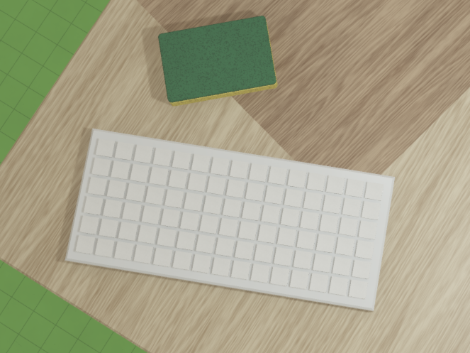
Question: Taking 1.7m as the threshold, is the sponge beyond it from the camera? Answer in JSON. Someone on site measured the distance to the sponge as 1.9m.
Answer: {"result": true}

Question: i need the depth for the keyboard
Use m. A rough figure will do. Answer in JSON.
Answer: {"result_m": 1.9}

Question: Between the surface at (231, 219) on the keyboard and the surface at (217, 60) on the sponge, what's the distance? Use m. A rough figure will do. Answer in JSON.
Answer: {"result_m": 0.2}

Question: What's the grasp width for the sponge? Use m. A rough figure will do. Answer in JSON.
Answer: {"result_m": 0.1}

